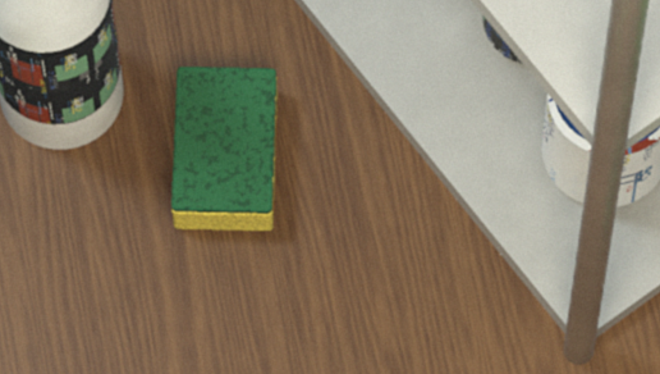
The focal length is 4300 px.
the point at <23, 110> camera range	2.58 m
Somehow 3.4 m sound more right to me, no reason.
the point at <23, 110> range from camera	2.58 m
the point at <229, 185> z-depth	2.58 m
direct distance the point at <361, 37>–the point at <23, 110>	0.21 m
